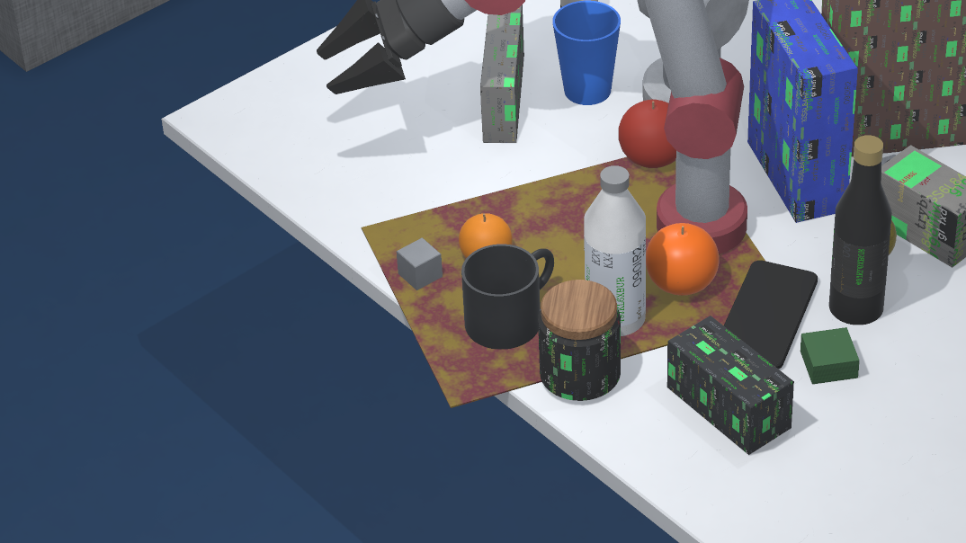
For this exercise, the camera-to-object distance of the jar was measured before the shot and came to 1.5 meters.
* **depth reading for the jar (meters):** 1.5
